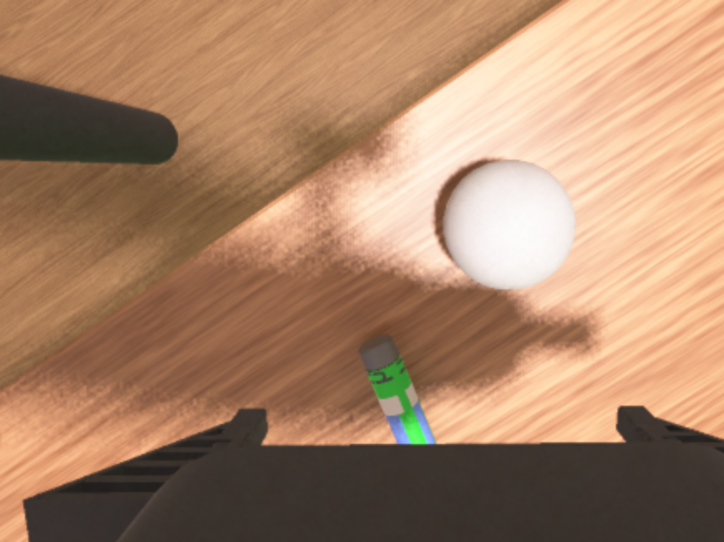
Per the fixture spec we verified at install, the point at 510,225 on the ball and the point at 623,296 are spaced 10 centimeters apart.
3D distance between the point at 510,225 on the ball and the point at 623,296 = 10 centimeters
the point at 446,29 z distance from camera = 86 centimeters
